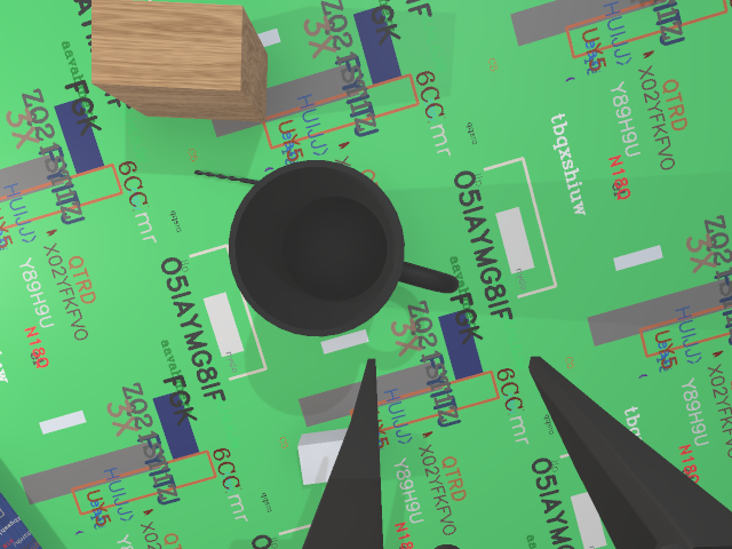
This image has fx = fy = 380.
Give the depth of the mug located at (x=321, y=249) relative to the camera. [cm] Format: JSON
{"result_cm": 26.4}
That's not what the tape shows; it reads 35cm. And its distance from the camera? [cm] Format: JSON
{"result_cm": 35}
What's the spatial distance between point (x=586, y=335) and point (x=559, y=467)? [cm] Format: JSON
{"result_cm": 13.2}
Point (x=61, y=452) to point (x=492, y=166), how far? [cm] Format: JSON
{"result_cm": 49.9}
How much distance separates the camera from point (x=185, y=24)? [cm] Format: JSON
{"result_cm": 27.5}
